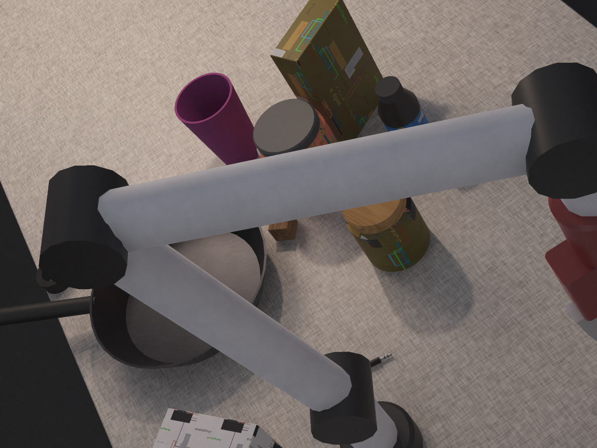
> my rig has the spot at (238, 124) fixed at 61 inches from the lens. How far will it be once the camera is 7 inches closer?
54 inches
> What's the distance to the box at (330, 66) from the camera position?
roughly 57.5 inches
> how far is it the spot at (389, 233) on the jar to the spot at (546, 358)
roughly 9.7 inches
